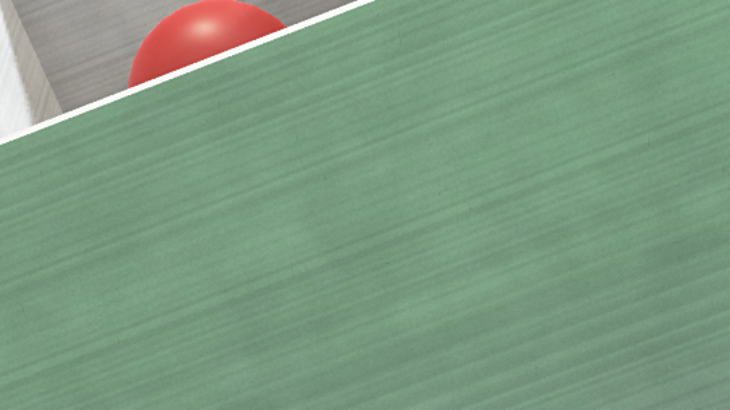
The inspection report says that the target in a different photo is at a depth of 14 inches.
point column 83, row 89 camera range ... 43 inches
